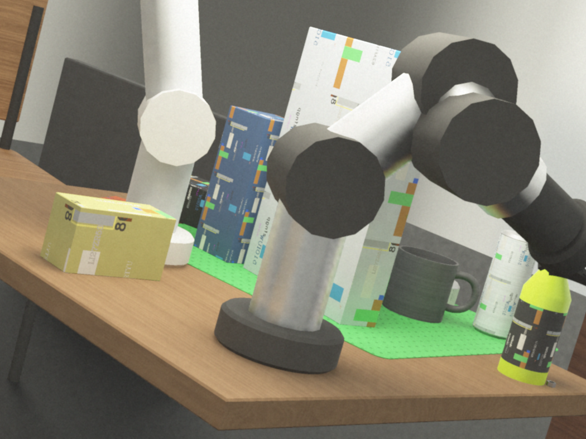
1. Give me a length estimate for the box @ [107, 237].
Around 0.13 meters.
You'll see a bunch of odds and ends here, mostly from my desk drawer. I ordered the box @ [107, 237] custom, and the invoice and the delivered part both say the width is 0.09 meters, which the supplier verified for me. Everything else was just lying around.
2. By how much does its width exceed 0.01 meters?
0.08 meters.
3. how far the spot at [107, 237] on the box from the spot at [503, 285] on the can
Around 0.57 meters.
